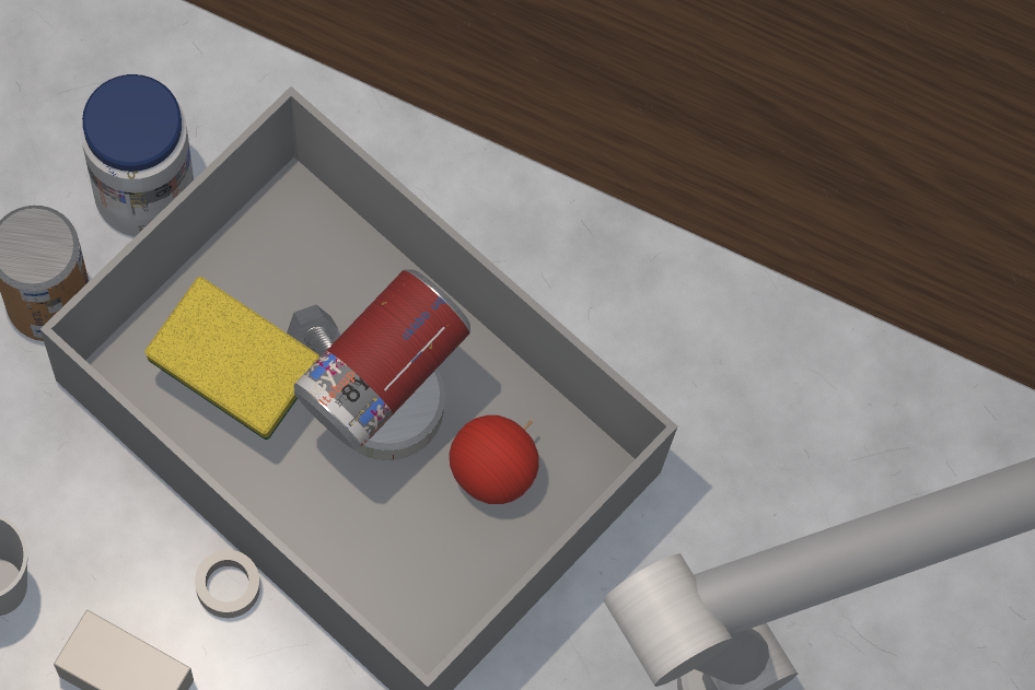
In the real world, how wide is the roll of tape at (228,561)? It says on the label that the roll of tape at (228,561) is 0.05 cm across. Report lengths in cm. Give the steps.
0.05 cm can't be right, so I'll go by the picture.
Depth ≈ 213.4 cm
Edge pixels: (195, 583), (259, 583)
Apparent span = 259 − 195 = 64 px
Focal length ≈ 2910 px
Actual span = depth × apparent span / focal length = 213.4 × 64 / 2910 = 4.7 cm
